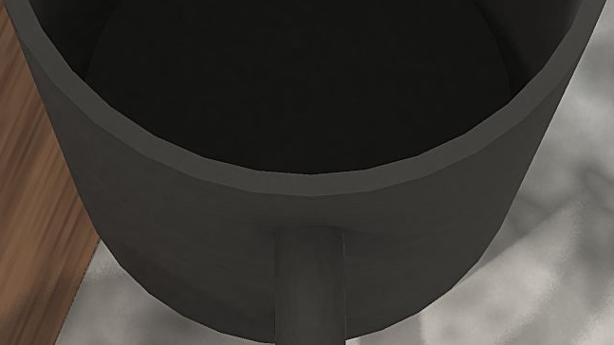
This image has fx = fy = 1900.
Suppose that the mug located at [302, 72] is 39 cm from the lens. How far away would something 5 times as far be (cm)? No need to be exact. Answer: Going by the figure you gave, it's 195 cm.
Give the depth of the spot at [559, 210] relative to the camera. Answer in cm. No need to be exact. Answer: The depth of the spot at [559, 210] is 39 cm.
